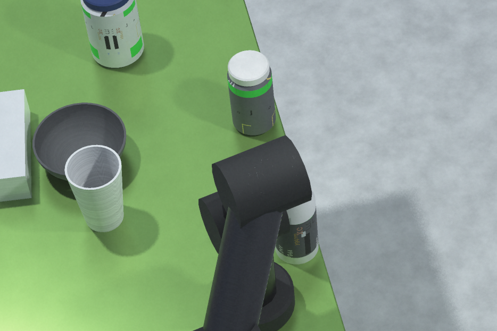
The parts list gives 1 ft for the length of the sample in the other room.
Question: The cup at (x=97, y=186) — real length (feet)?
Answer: 0.4

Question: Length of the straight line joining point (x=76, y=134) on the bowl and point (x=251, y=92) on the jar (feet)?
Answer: 0.9

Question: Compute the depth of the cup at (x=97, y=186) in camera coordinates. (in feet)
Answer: 7.5

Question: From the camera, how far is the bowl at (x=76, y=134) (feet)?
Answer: 7.8

